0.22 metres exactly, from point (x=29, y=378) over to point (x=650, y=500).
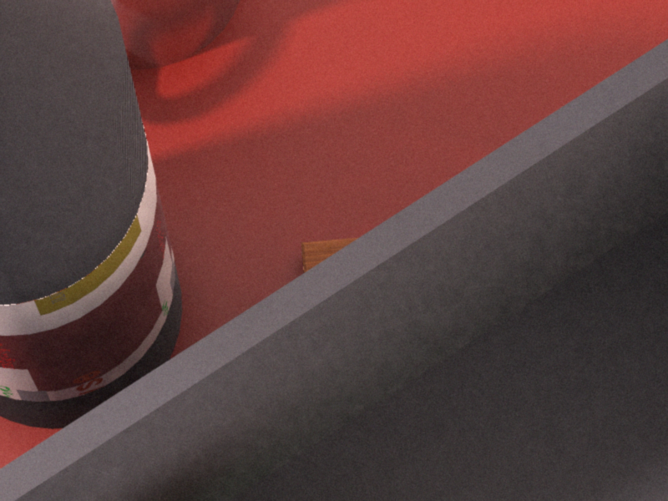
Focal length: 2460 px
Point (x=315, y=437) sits 0.849 metres from the camera.
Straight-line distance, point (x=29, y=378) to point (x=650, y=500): 0.22 metres.
